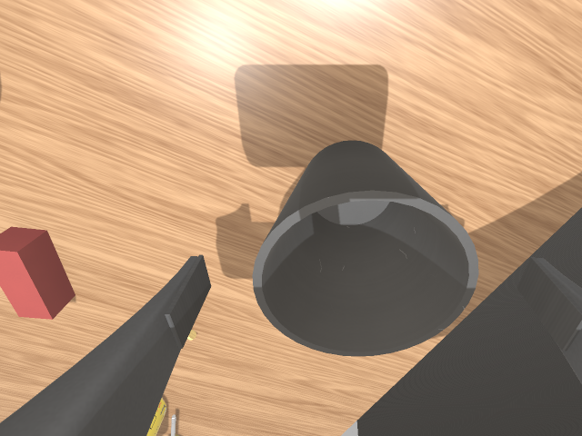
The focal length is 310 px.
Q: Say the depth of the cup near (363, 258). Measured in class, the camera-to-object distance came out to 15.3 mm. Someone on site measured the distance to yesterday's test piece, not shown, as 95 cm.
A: That 15.3 mm doesn't fit this picture. I'd estimate 15.3 cm.
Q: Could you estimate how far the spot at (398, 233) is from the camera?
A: 14.7 cm.
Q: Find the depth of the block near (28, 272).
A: 19.5 cm.
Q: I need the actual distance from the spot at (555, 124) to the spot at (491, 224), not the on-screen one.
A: 6.1 cm.
